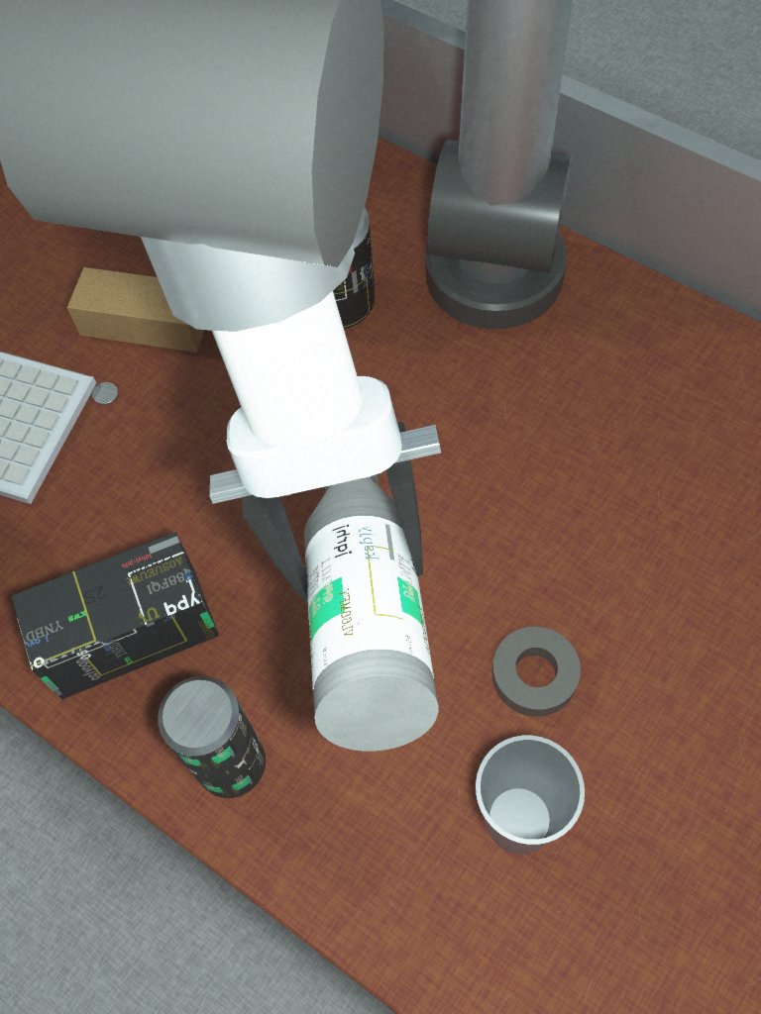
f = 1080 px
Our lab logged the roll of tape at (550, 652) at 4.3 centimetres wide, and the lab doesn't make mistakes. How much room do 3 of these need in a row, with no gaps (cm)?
It works out to 12.9 centimetres.
